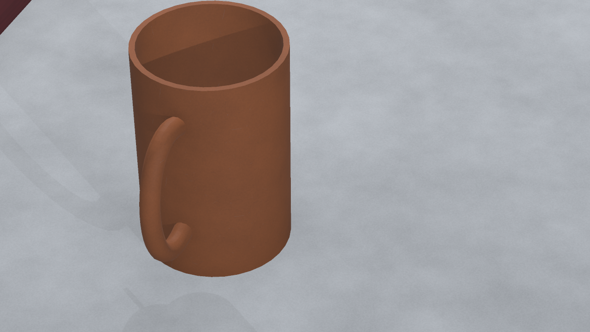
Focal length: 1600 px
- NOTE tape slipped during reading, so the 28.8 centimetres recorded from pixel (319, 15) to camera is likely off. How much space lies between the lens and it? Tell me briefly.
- Depth: 98.9 centimetres.
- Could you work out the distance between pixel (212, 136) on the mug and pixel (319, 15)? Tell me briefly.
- Just about 26.1 centimetres.
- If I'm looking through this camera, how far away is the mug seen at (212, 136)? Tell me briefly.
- The depth is 74.6 centimetres.
